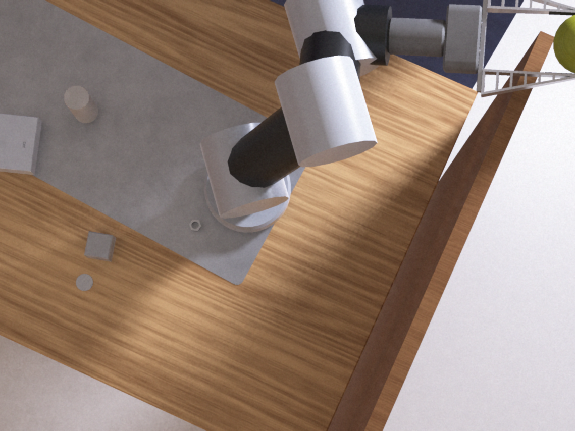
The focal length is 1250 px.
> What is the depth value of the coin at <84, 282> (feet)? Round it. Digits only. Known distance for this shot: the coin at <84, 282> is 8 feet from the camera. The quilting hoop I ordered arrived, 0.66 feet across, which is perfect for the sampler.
8
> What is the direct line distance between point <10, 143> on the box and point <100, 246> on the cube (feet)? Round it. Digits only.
1
